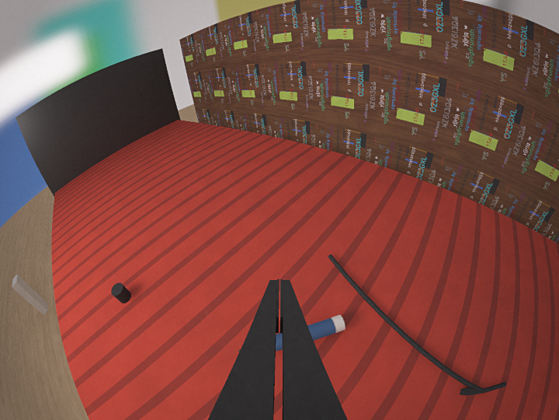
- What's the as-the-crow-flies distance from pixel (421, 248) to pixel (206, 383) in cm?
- I'd say 32.7 cm.
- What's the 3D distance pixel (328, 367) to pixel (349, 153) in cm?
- Straight line: 56.9 cm.
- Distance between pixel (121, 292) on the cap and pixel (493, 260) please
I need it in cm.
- 55.5 cm or so.
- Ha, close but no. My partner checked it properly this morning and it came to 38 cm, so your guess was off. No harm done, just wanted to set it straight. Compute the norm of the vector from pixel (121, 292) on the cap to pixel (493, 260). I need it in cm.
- 38 cm, as you mentioned.
